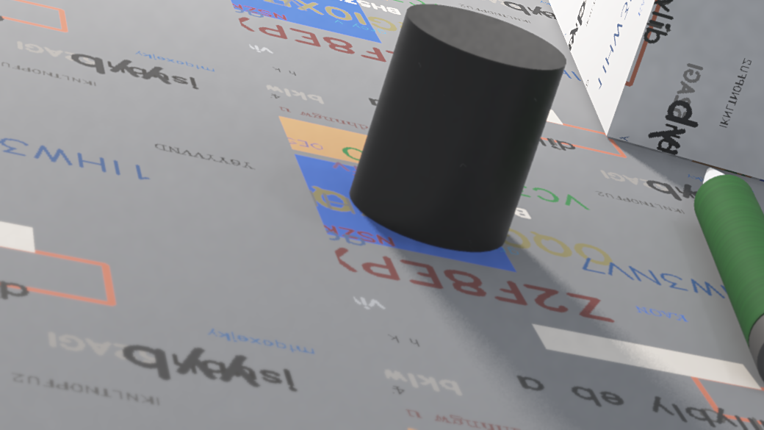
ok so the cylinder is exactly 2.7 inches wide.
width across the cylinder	2.7 inches
